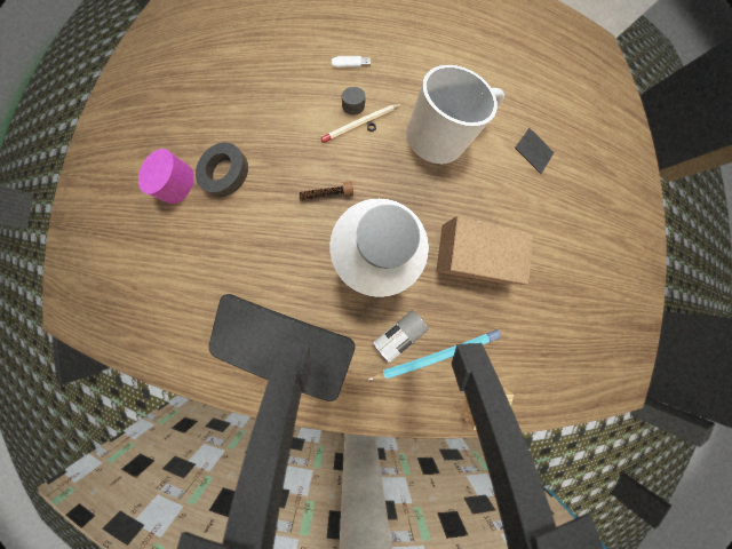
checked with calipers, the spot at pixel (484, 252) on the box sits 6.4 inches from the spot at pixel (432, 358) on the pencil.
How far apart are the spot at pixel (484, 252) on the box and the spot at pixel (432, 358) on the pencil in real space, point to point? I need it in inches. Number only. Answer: 6.4
